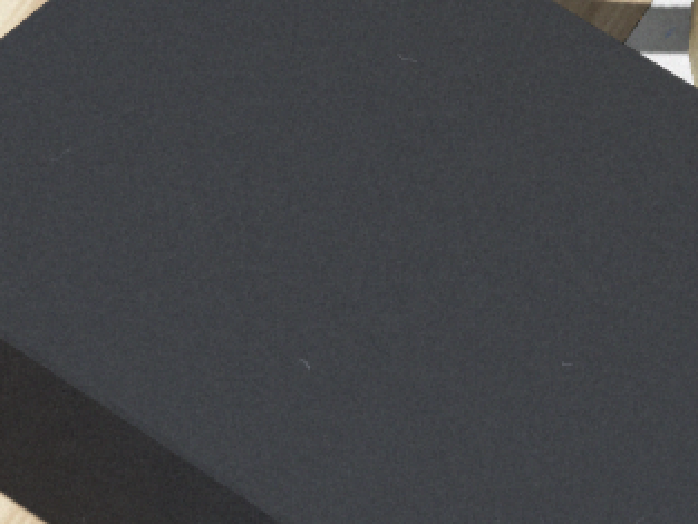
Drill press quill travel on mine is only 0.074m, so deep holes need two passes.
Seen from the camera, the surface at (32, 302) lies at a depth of 0.91m.
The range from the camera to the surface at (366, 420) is 0.896m.
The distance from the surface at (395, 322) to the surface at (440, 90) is 0.045m.
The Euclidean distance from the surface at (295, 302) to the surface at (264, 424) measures 0.023m.
